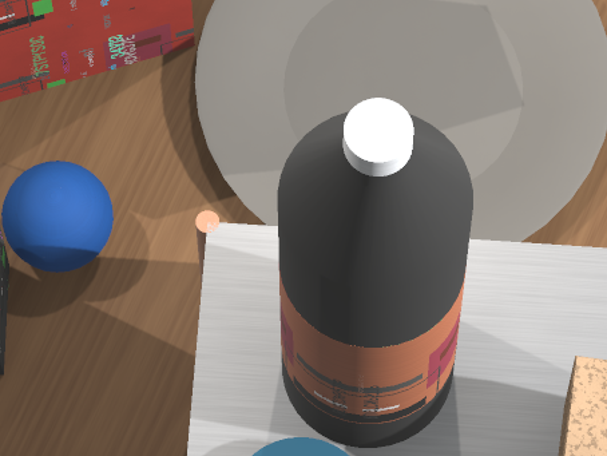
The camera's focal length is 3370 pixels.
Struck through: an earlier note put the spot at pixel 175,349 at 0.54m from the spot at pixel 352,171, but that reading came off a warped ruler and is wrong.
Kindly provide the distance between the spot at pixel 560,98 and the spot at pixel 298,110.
0.16m
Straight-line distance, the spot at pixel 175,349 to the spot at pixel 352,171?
0.58m
